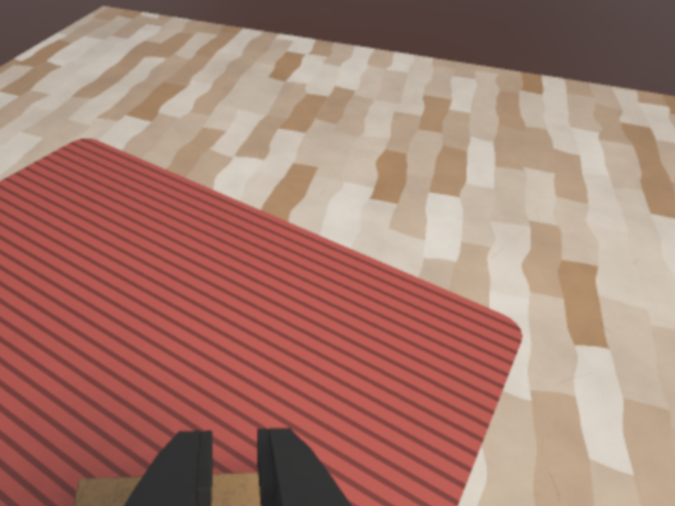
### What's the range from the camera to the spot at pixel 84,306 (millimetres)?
Estimated at 335 mm.

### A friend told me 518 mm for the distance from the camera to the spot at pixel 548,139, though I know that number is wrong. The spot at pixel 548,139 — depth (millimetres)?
It's 566 mm away.

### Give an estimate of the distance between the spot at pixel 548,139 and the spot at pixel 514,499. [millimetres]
It's about 374 mm.

